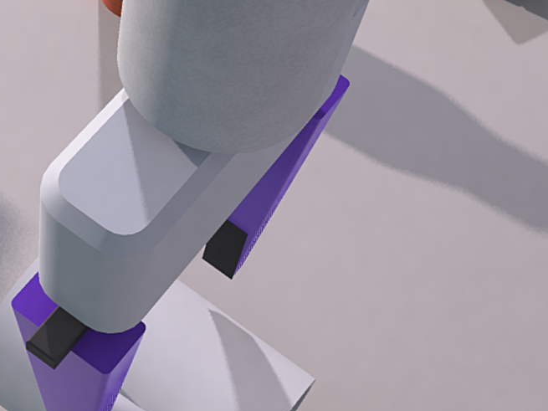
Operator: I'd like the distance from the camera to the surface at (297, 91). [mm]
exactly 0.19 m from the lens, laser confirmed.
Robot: 190mm.
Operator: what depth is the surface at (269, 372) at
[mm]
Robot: 329mm.
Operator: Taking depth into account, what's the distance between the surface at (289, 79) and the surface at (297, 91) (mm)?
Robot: 5mm.
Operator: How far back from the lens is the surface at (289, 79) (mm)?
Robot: 185mm.
